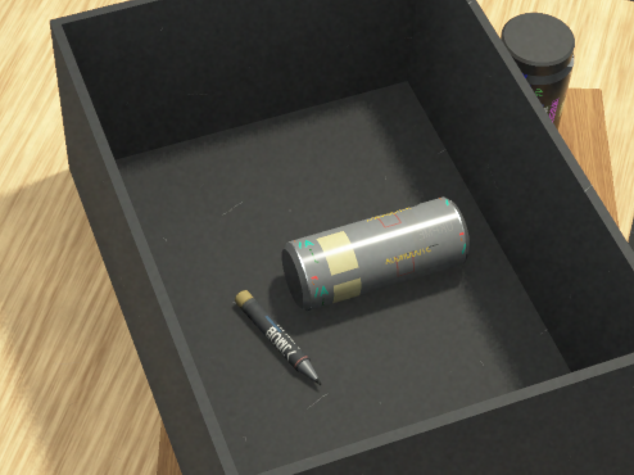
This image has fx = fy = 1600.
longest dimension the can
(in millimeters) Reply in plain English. Roughly 139 mm.
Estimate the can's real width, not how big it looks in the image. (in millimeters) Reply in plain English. The can: about 52 mm.
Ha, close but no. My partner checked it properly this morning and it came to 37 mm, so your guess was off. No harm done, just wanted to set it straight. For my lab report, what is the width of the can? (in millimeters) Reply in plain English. It's 37 mm.
